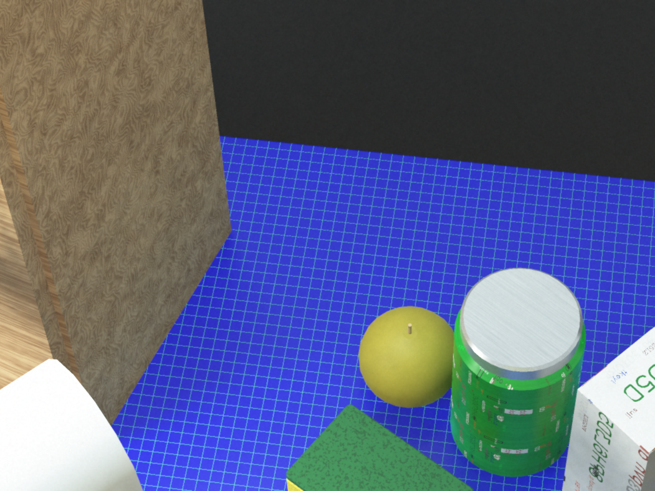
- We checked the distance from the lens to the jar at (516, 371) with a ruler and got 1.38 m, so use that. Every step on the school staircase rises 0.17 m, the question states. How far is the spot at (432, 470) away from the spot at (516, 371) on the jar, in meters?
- 0.15 m
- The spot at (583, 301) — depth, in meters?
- 1.6 m
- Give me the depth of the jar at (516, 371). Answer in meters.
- 1.38 m
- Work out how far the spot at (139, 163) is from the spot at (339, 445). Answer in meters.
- 0.28 m
